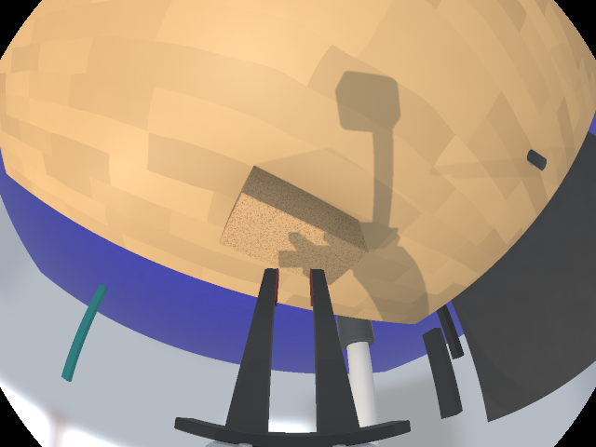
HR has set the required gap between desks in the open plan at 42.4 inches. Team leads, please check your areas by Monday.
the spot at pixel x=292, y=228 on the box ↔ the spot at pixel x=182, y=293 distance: 76.1 inches
